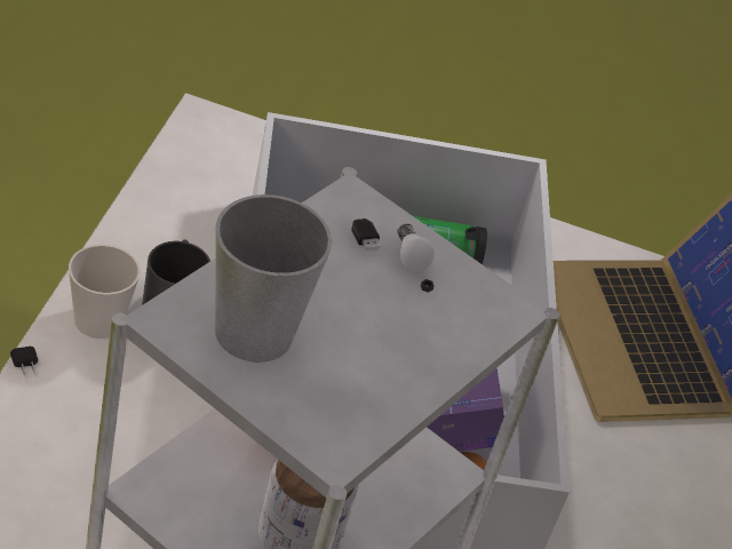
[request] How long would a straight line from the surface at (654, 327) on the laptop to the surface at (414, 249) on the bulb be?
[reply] 1.07m.
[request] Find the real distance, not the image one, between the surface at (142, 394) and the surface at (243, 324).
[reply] 0.89m.
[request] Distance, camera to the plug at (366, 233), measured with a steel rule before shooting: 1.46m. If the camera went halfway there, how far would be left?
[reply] 0.73m.
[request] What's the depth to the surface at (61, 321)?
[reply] 2.3m.
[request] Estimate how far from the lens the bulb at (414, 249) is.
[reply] 1.43m.
